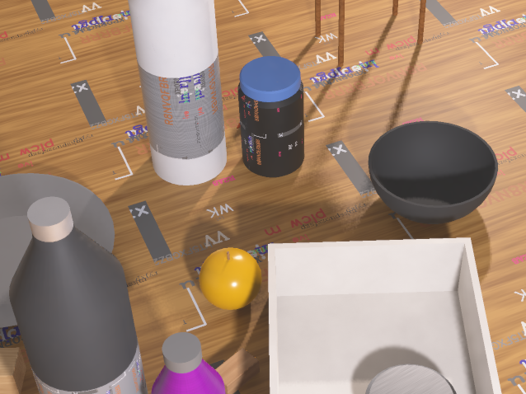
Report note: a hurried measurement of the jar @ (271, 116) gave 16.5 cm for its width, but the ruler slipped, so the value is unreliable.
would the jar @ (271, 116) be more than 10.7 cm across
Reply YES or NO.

NO

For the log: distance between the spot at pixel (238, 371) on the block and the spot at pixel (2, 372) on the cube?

Measured point to point, the spot at pixel (238, 371) on the block and the spot at pixel (2, 372) on the cube are 22.3 cm apart.

